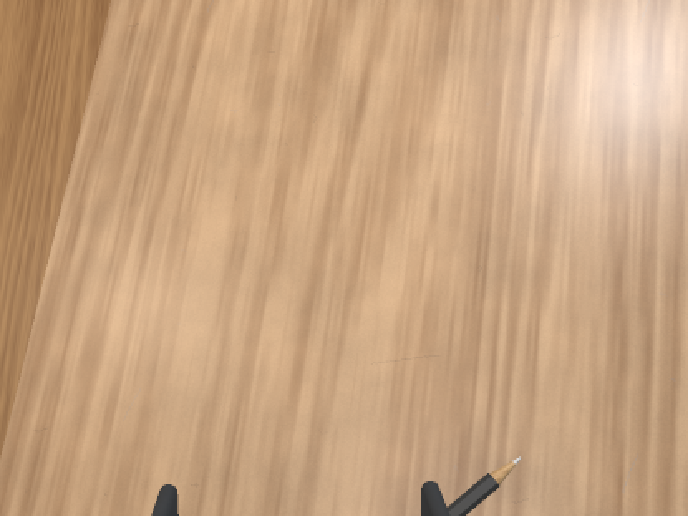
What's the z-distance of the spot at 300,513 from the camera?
It's 36.1 centimetres away.
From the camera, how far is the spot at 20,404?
39.3 centimetres or so.
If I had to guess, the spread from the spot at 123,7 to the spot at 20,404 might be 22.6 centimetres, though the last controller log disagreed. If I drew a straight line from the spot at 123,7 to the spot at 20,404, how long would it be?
Approximately 22.4 centimetres.
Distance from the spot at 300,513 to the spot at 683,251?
Roughly 20.5 centimetres.
